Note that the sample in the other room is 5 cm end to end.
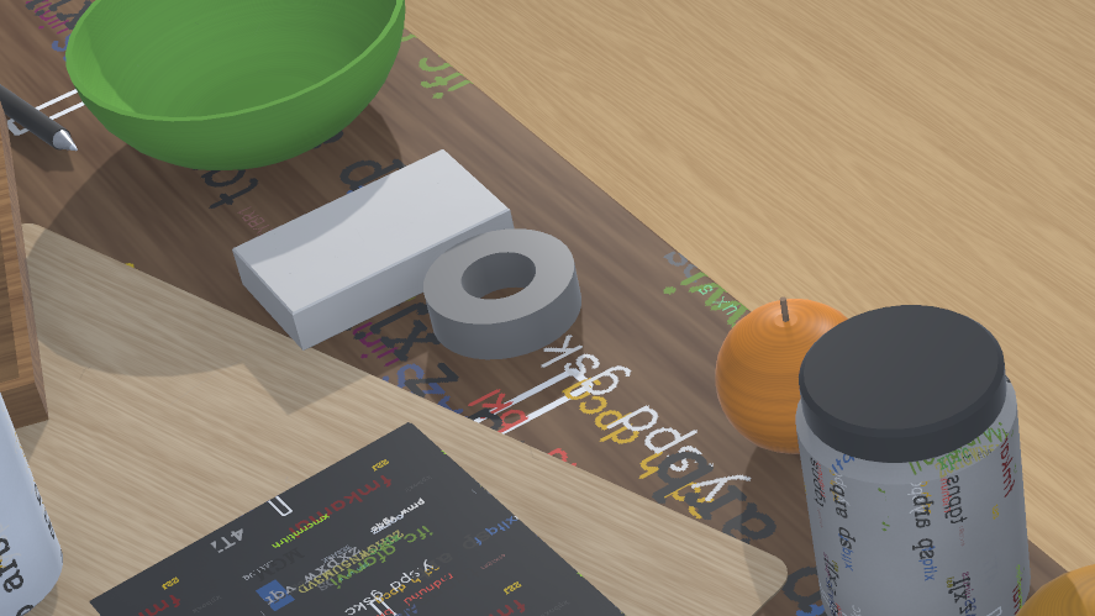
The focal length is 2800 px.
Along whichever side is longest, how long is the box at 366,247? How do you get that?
Depth ≈ 120.8 cm
Edge pixels: (260, 303), (491, 193)
Size in pixels = sqrt((491 - 260)^2 + (303 - 193)^2) = 256 px
Physical size = depth * size in pixels / focal length = 120.8 * 256 / 2800 = 11.0 cm
